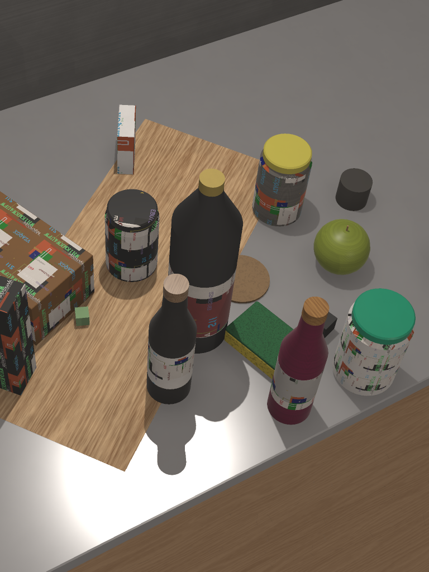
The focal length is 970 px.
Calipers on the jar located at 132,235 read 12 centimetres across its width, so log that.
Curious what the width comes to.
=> 12 centimetres
